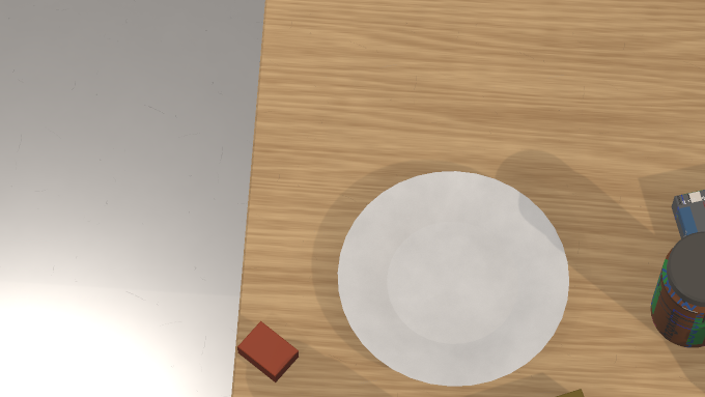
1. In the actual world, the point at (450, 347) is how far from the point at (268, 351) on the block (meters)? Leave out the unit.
0.17
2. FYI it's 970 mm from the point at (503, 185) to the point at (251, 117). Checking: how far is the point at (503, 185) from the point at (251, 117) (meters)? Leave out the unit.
0.97
